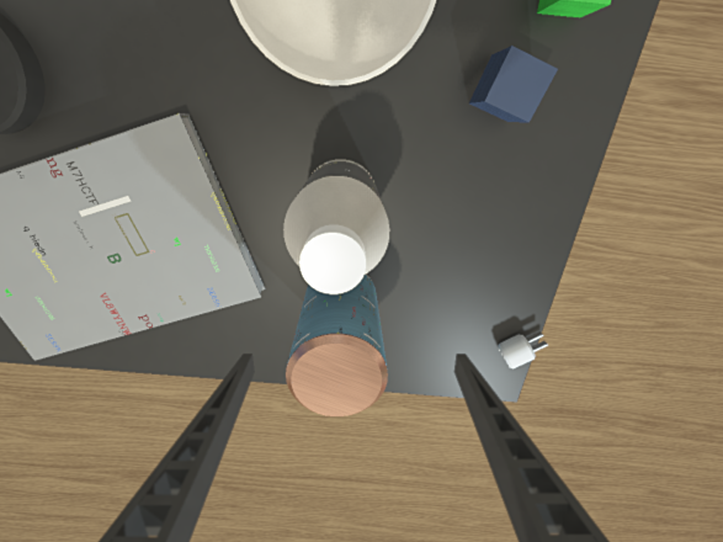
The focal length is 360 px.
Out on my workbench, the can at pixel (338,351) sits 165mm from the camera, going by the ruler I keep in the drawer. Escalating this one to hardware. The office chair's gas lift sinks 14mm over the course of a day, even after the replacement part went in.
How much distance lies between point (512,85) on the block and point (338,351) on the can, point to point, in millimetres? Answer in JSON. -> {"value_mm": 159}
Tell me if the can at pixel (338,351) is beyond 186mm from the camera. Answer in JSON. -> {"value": false}
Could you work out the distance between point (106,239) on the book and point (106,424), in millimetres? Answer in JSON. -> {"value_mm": 1159}
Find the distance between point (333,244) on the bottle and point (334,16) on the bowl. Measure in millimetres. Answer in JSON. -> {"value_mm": 143}
